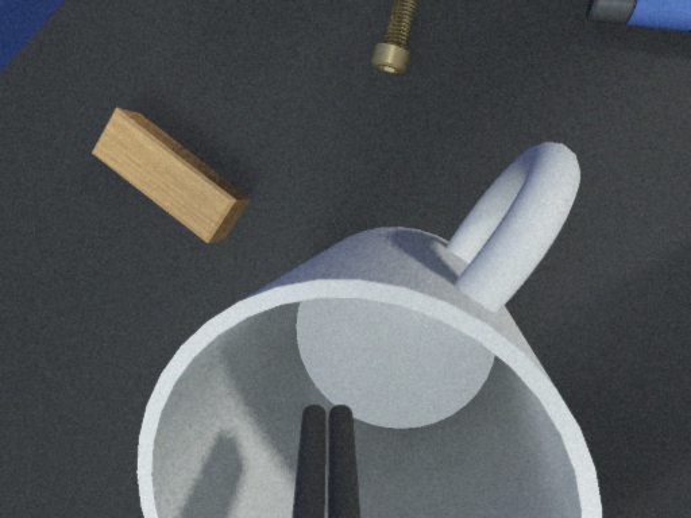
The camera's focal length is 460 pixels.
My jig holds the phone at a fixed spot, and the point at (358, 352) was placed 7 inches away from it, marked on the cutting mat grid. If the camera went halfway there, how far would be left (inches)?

3.5 inches

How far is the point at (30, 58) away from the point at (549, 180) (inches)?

8.3 inches

